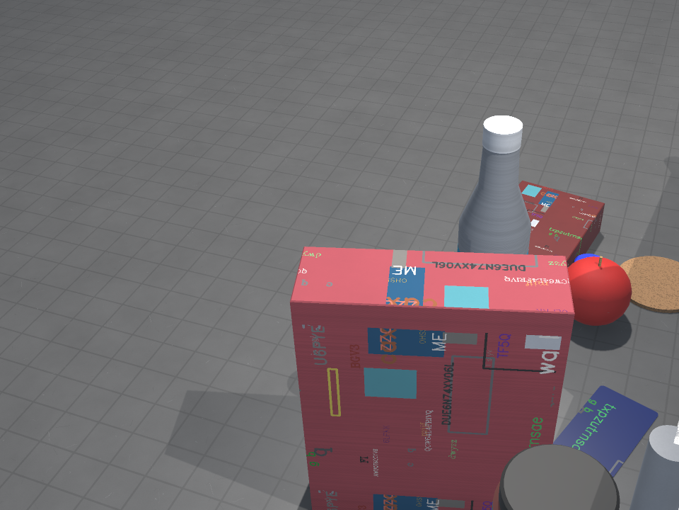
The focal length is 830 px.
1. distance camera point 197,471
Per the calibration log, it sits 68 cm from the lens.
It's 68 cm, as stated.
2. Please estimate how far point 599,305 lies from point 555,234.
Straight line: 11.5 cm.
